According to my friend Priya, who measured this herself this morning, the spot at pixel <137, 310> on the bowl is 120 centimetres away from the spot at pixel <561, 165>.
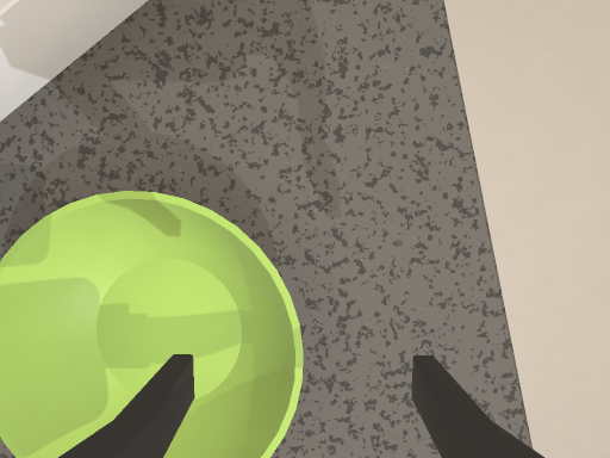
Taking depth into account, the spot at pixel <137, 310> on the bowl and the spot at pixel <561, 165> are 120 centimetres apart.
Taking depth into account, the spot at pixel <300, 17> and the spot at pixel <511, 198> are 105.5 centimetres apart.
